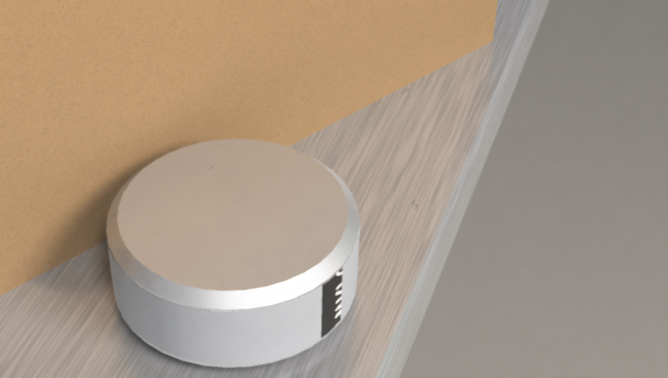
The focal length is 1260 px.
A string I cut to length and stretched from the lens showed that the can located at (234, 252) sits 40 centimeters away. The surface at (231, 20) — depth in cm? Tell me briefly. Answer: 43.9 centimeters.
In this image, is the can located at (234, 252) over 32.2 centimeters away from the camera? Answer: yes
